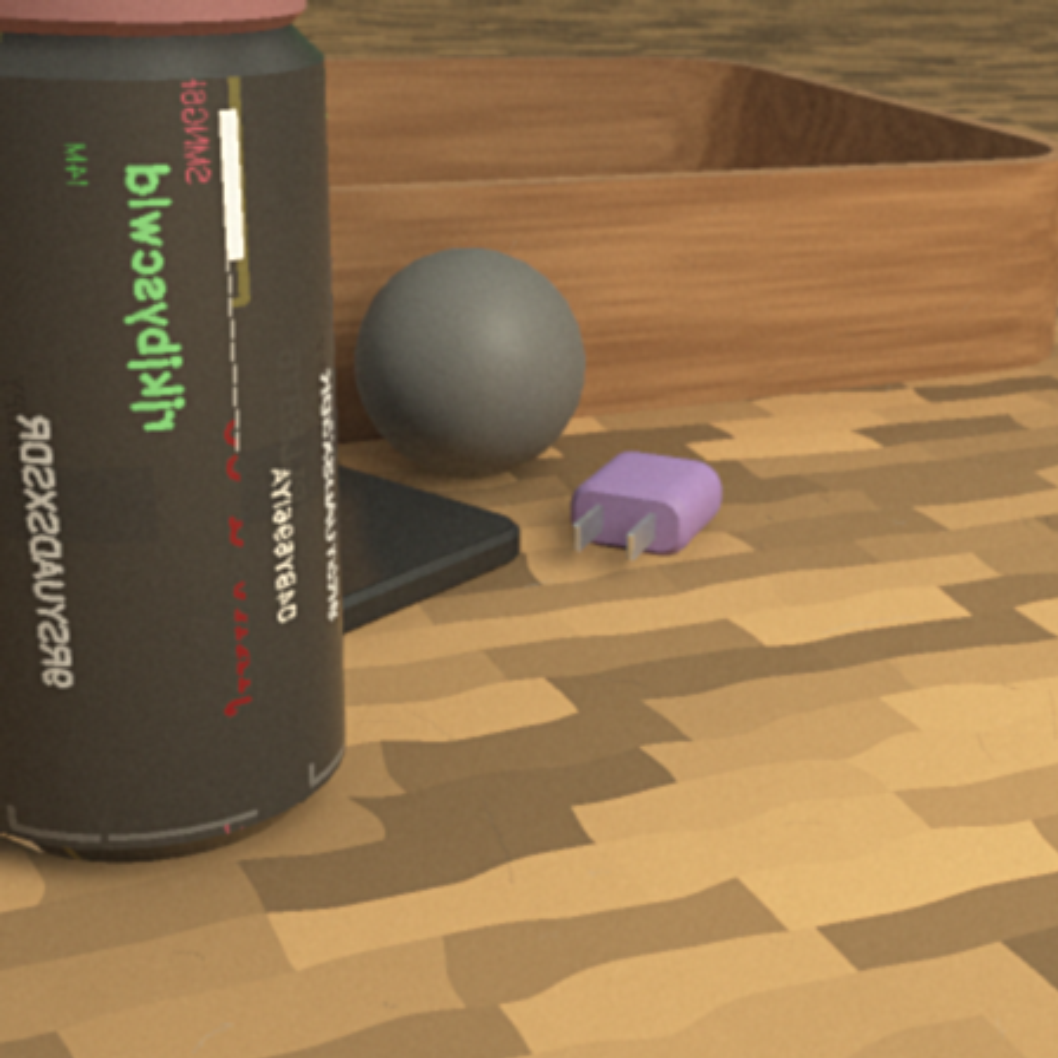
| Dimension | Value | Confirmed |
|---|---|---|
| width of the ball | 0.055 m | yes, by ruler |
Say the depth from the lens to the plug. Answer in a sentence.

The depth of the plug is 0.413 m.

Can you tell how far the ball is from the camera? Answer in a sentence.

Relative to the camera, the ball sits at a depth of 0.427 m.

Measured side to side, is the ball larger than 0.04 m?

Yes

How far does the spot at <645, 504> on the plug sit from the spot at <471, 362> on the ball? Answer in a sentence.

Measured in 3D, the distance from the spot at <471, 362> on the ball to the spot at <645, 504> on the plug is 0.056 m.

